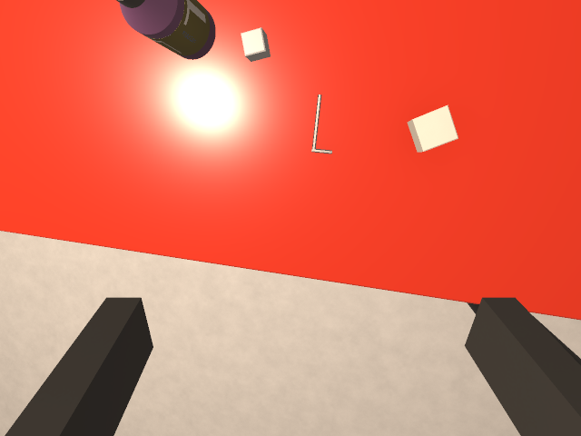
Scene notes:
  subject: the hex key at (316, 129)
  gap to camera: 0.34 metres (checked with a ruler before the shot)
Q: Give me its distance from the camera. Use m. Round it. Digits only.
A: 0.34
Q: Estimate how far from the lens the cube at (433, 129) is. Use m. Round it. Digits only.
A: 0.29
